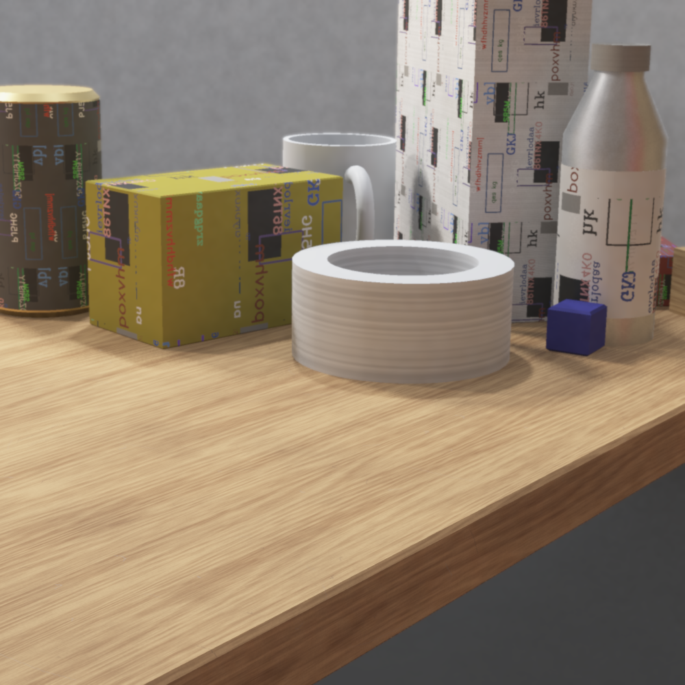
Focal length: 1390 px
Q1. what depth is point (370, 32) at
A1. 435.3 cm.

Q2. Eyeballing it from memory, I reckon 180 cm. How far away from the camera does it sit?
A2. 435.3 cm.

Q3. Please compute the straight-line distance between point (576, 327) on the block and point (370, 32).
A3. 377.6 cm.

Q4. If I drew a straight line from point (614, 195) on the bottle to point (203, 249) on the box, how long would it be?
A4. 21 cm.

